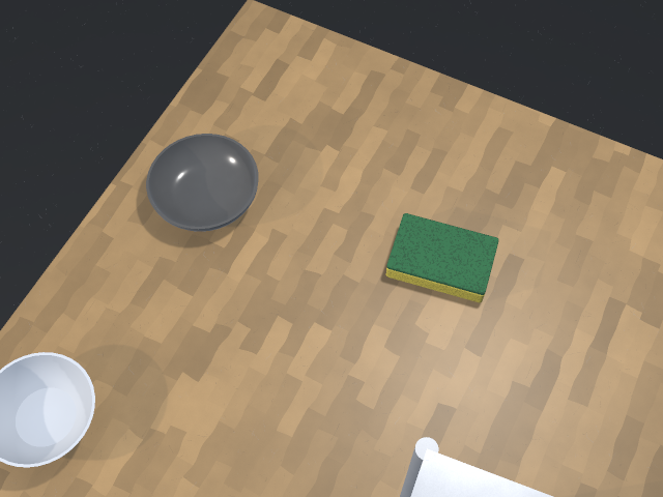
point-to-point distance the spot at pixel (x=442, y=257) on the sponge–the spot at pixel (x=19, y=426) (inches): 19
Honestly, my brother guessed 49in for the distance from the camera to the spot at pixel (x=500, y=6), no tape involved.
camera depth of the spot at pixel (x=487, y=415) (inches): 34
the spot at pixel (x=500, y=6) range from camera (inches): 90
